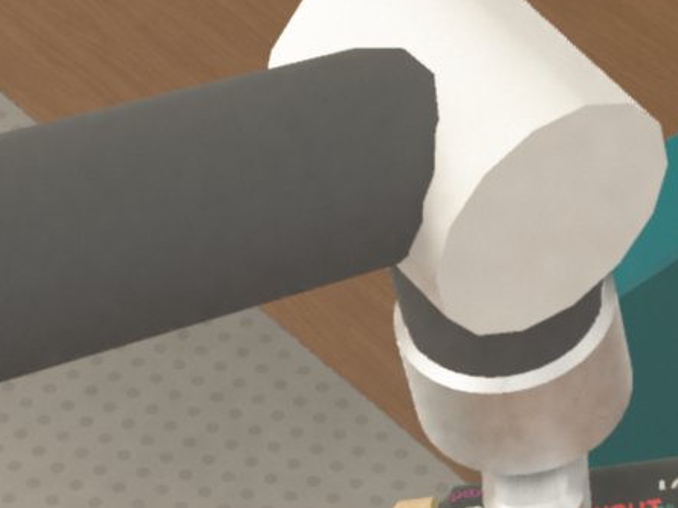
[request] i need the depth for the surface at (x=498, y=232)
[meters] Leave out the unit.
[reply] 0.887
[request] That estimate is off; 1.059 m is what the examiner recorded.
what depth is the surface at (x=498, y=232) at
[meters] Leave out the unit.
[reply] 1.059
